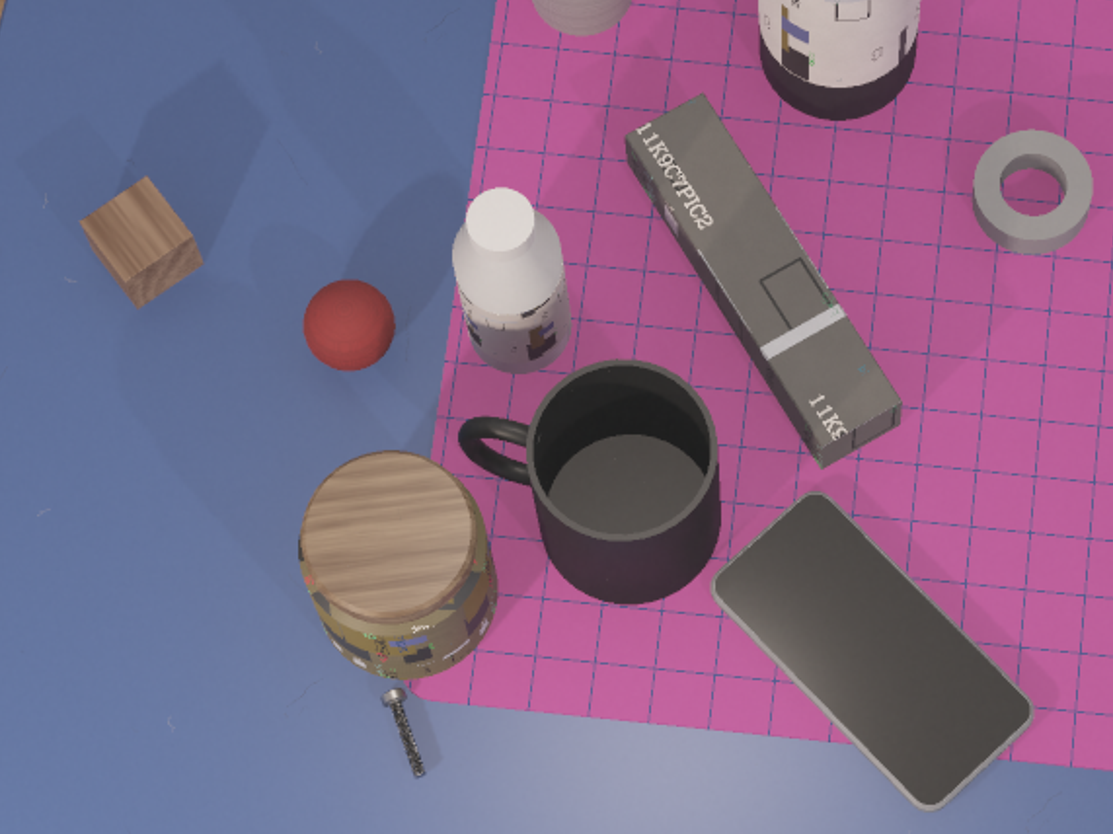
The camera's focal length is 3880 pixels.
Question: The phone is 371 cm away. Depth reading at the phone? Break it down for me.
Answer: Distance = 371.0 cm (as stated)
No estimate is needed, so the answer is 371.0 cm.
